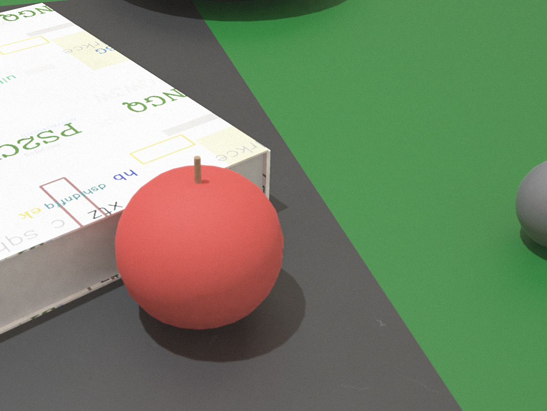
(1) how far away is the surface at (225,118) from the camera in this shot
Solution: 43.4cm
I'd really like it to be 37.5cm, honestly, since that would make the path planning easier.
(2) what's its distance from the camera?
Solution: 43.4cm
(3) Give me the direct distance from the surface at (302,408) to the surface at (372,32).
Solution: 33.1cm
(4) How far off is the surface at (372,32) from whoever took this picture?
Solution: 53.8cm
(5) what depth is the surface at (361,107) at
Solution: 45cm
